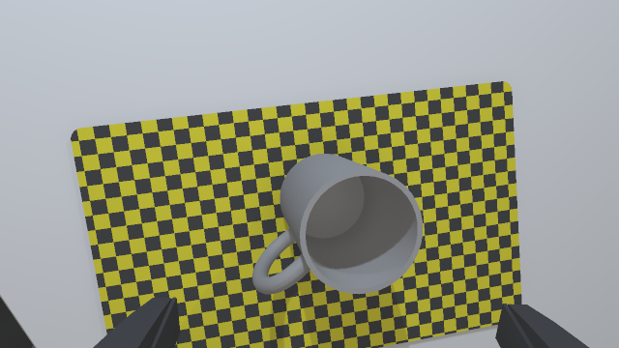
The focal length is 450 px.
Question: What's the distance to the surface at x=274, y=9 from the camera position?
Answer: 32.4 centimeters

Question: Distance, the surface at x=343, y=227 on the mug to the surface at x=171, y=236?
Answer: 12.7 centimeters

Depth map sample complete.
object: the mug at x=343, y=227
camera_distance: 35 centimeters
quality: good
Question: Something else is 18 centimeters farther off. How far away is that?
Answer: 53 centimeters

